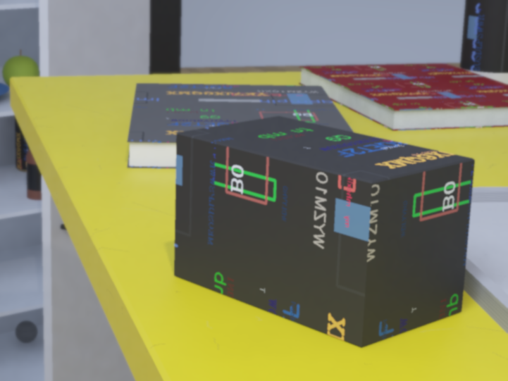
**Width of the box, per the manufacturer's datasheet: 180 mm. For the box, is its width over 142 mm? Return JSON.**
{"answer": true}

